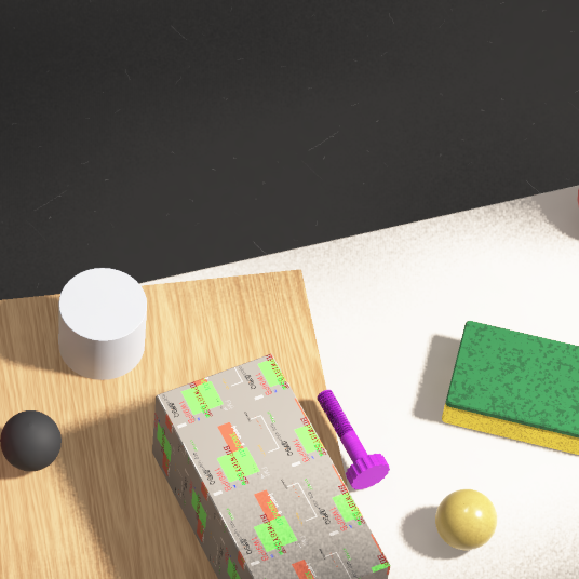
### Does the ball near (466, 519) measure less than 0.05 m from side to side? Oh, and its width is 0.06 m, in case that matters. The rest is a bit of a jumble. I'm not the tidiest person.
no

